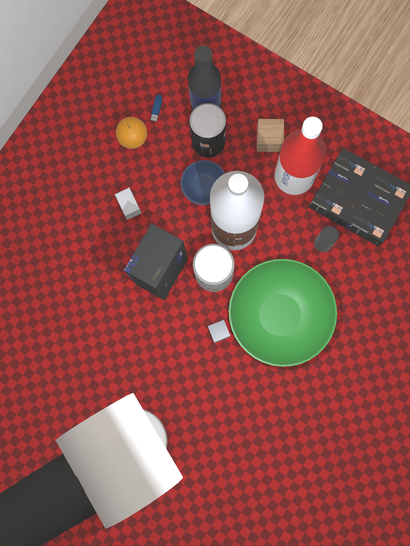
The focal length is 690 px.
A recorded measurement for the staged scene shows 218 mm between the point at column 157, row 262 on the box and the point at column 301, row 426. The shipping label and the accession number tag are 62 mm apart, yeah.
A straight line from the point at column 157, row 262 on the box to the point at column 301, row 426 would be 218 mm long.
